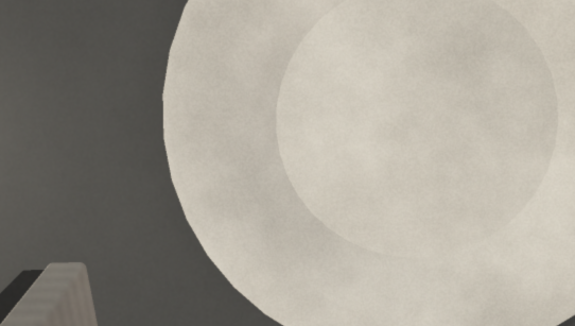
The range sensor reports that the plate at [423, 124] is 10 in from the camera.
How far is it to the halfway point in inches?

5 in

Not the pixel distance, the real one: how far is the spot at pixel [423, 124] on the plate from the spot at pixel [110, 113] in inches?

5.1 in

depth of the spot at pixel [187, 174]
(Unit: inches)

10.3 in

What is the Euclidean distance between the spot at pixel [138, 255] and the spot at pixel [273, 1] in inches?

5 in

